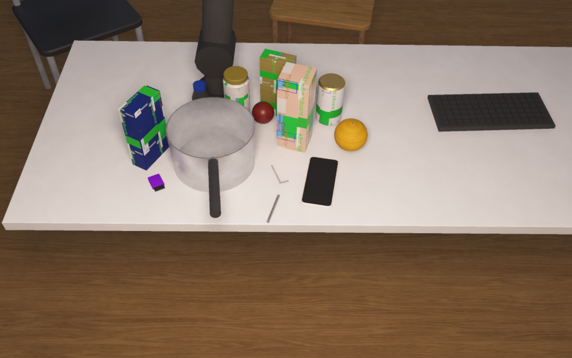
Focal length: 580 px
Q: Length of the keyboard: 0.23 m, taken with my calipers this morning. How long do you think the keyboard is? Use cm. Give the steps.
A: True span = 23.0 cm (given)
Answer: 23.0 cm
